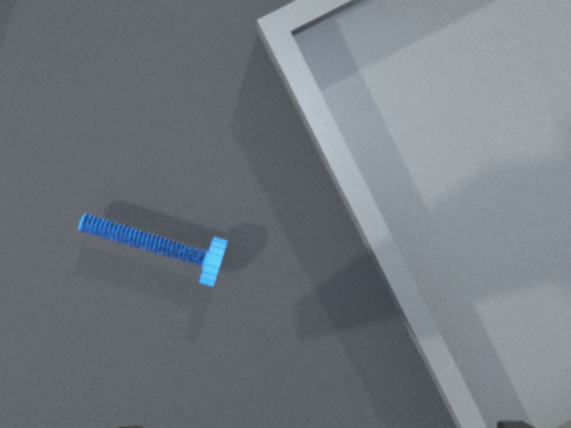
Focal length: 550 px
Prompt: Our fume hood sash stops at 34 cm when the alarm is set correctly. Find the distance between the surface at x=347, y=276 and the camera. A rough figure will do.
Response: 18 cm.

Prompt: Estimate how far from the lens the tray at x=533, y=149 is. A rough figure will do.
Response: Maybe 18 cm.

